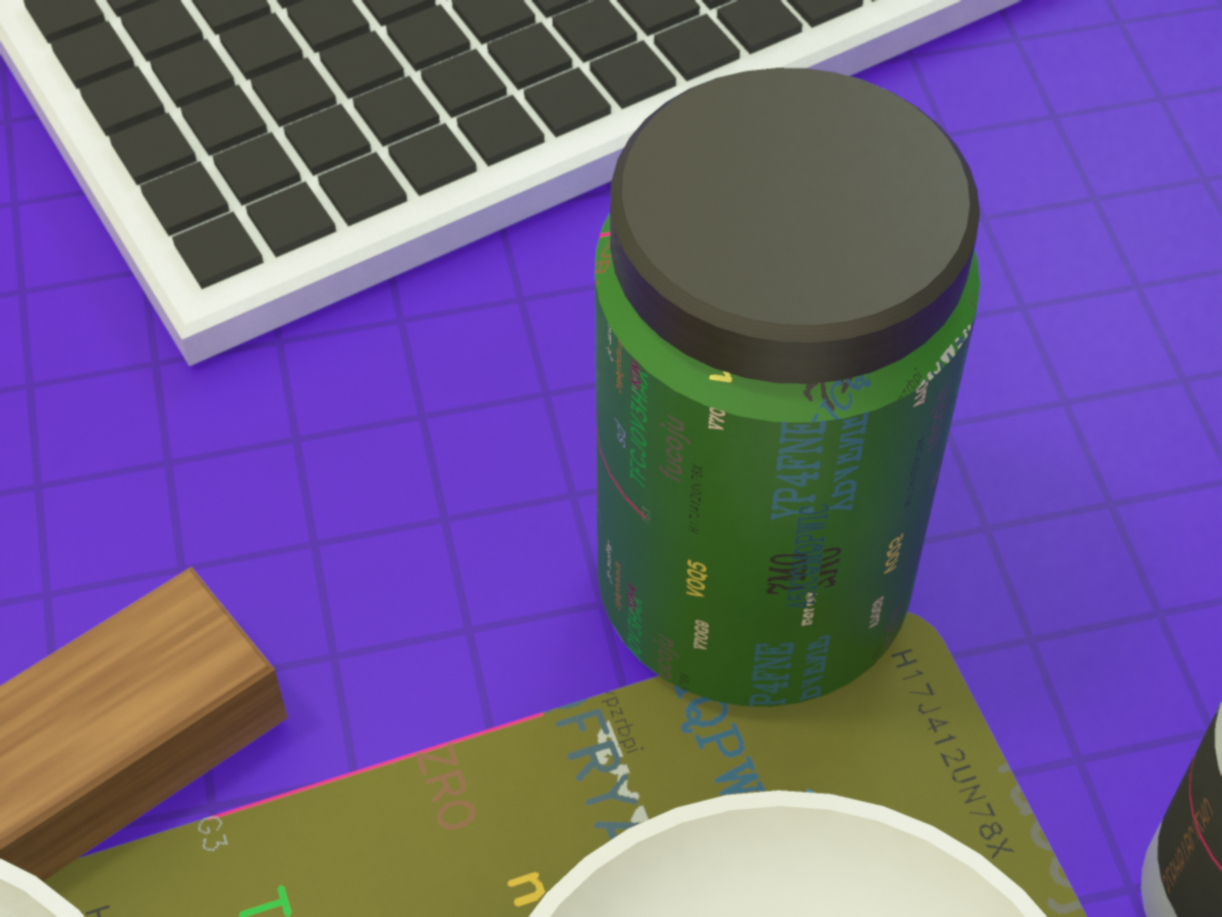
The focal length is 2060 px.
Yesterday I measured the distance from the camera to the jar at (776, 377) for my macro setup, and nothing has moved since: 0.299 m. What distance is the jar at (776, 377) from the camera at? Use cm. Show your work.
Depth ~ 29.9 cm (your figure)
There's nothing to calculate: the depth is 29.9 cm.
